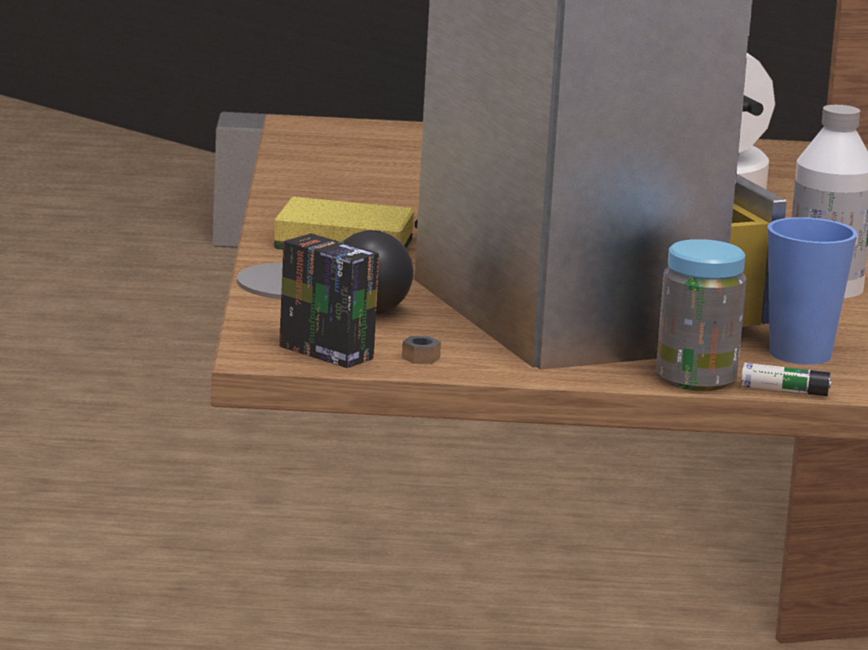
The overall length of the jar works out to 0.1m.
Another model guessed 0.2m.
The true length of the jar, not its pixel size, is 0.1m.
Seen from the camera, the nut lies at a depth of 2.3m.
